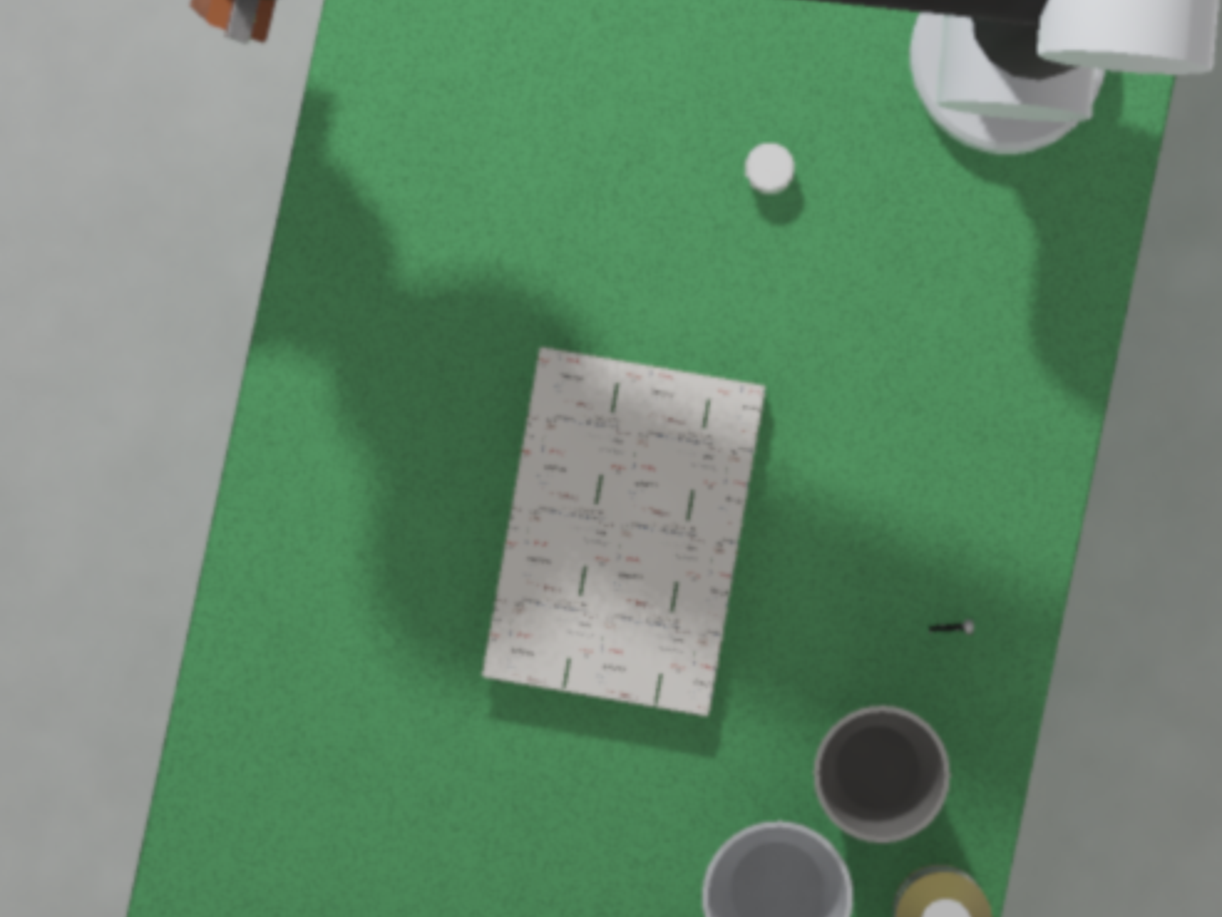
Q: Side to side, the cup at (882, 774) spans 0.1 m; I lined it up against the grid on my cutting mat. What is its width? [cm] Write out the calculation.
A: True span = 10.0 cm (your figure)
There's nothing to calculate: the width is 10.0 cm.
